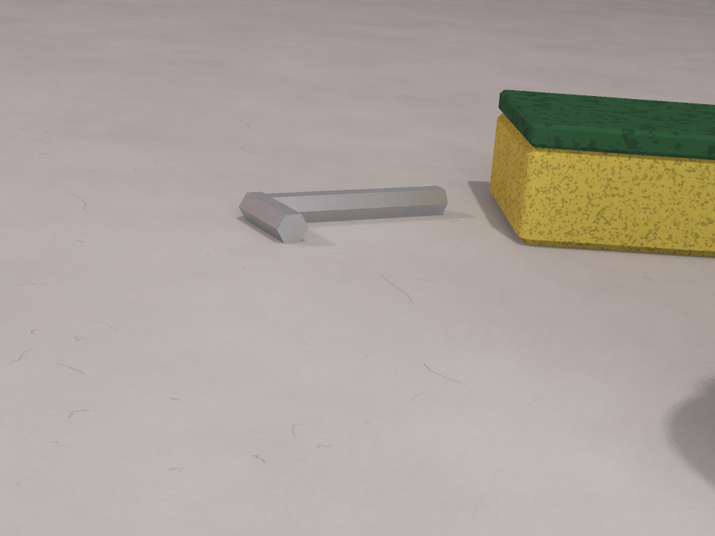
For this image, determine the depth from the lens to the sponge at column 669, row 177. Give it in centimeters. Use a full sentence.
Along the camera's viewing axis, the sponge at column 669, row 177 is 31.1 cm out.
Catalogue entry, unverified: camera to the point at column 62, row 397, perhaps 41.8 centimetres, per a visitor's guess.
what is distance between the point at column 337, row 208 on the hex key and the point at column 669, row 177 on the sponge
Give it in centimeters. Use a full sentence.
Measured in 3D, the distance from the point at column 337, row 208 on the hex key to the point at column 669, row 177 on the sponge is 8.3 cm.
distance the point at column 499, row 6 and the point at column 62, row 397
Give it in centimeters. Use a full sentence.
The Euclidean distance from the point at column 499, row 6 to the point at column 62, row 397 measures 94.1 cm.
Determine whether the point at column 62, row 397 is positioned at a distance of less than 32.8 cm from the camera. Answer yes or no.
Yes.
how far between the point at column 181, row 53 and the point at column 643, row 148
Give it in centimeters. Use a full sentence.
From the point at column 181, row 53 to the point at column 643, row 148 it is 36 cm.
